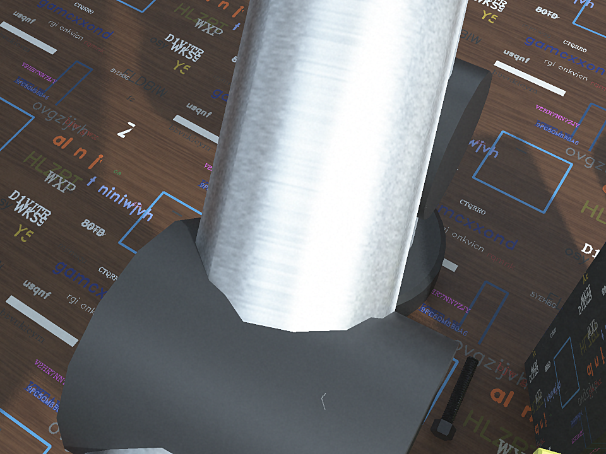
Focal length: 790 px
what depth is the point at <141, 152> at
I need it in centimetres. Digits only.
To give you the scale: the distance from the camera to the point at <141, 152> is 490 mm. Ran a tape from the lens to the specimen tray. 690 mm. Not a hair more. 49
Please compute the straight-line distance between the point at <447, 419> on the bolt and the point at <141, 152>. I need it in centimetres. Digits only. 24.3
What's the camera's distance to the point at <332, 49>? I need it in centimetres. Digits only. 16.8
